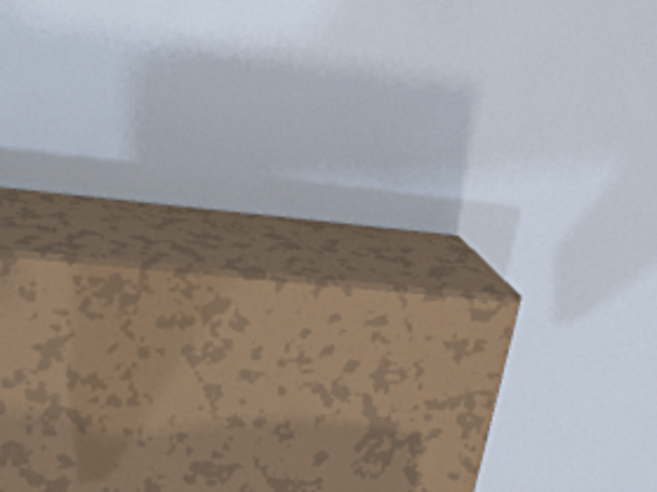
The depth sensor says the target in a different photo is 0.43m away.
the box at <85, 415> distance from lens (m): 0.152
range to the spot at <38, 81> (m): 0.164
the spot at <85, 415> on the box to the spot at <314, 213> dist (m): 0.053
